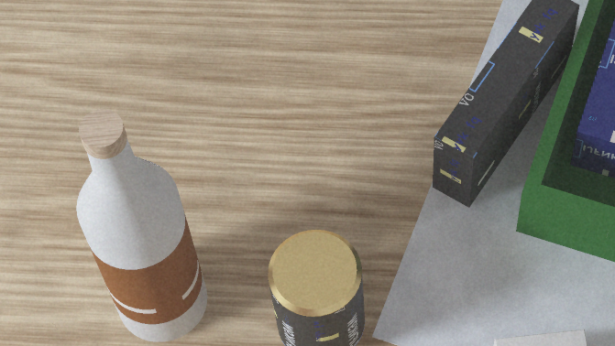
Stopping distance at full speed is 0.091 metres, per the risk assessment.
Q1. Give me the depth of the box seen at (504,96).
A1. 1.26 metres

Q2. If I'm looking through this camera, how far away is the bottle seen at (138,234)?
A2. 1.108 metres

